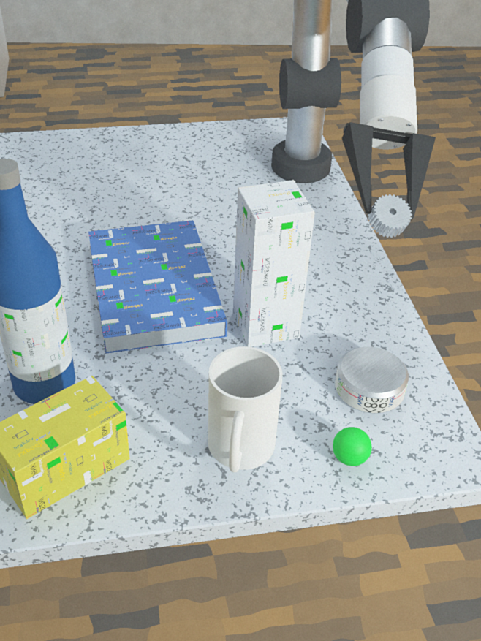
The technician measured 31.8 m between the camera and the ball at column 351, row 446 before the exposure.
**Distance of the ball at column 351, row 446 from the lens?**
It looks closer to 31.8 inches, so I'd double-check that 31.8 m.

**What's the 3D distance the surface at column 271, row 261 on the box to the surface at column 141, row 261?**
roughly 9.6 inches

